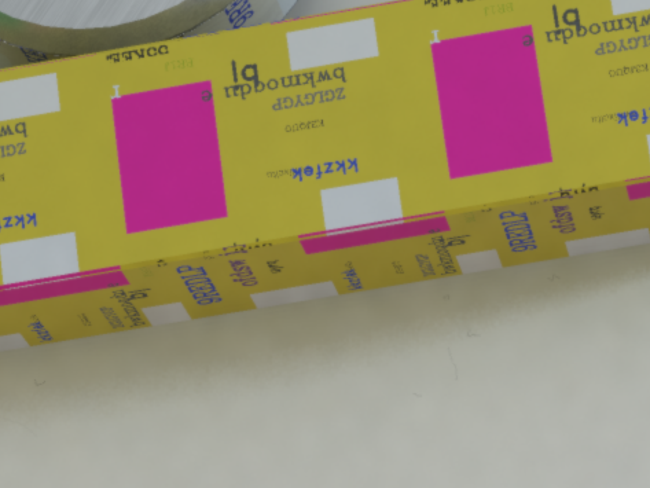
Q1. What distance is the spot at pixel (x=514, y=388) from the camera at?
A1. ~789 mm

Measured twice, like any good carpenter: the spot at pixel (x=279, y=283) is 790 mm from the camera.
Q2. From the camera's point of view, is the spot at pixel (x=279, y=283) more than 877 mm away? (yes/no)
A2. no

